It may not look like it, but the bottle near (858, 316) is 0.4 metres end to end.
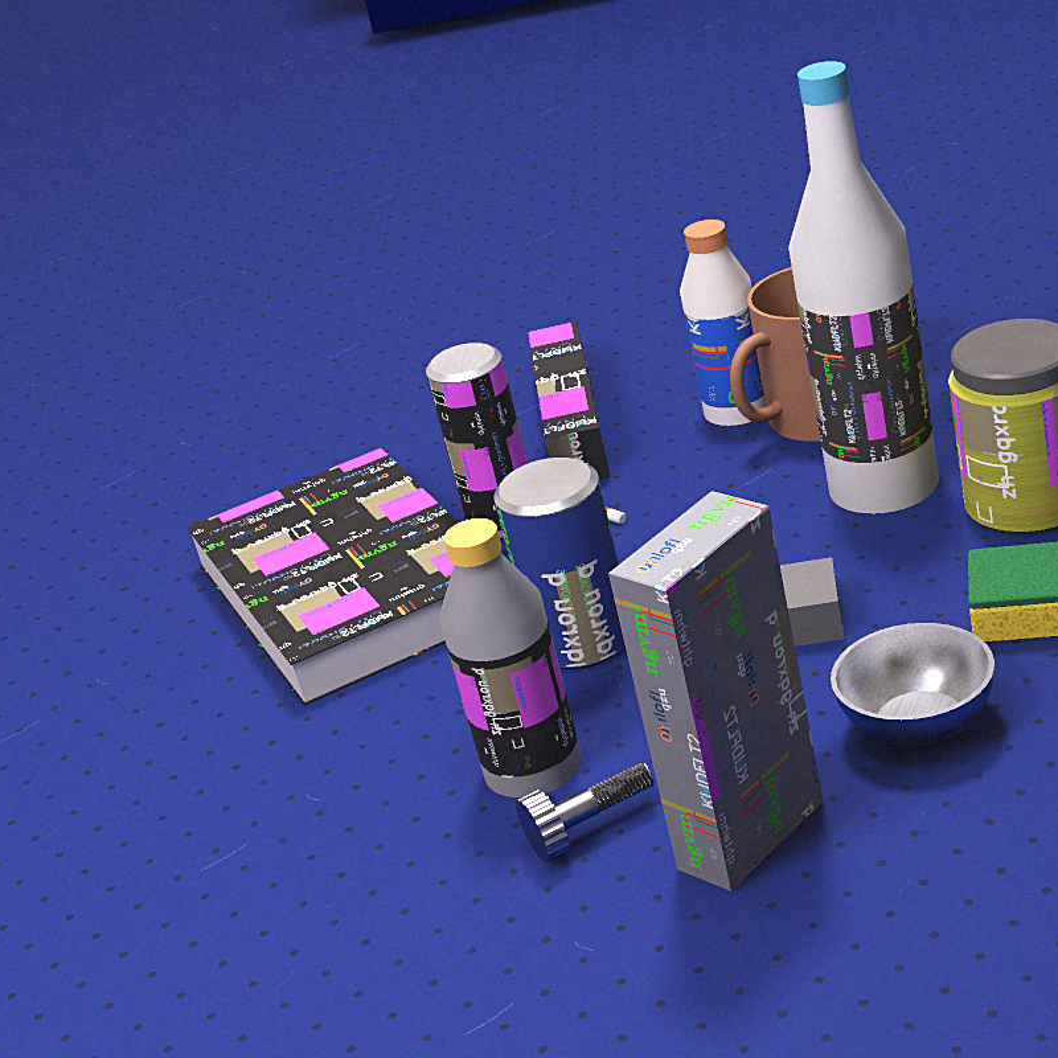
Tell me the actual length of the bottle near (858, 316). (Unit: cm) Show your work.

Real span = 40.0 cm (from the question)
No estimate is needed, so the answer is 40.0 cm.
